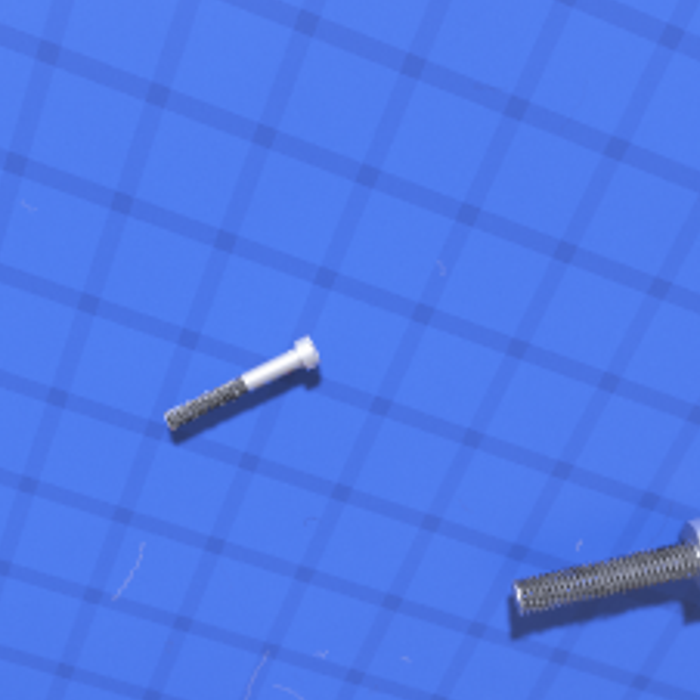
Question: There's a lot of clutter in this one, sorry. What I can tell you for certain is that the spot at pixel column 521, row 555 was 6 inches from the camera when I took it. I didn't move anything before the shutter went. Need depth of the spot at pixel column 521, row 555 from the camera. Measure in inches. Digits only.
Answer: 6

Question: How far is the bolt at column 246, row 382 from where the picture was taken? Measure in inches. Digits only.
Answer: 5

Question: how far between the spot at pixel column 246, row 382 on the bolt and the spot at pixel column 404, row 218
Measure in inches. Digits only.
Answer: 1

